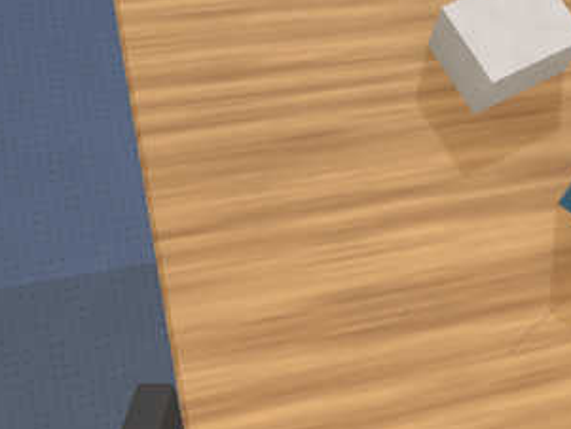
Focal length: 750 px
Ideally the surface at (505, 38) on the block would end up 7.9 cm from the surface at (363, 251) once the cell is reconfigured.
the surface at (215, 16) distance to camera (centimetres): 31.8
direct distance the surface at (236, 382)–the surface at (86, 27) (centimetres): 87.3
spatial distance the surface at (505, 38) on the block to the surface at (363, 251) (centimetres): 10.1
